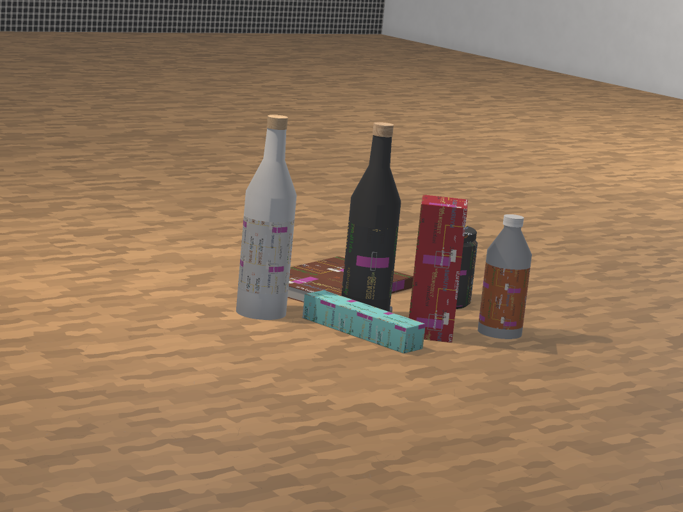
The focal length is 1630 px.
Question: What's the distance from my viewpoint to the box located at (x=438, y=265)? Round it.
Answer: About 2.4 m.

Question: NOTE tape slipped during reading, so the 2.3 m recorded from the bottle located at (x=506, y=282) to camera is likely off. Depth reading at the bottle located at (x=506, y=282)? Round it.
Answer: Somewhere near 2.4 m.

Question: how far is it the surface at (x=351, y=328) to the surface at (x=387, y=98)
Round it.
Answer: The distance is about 2.5 m.

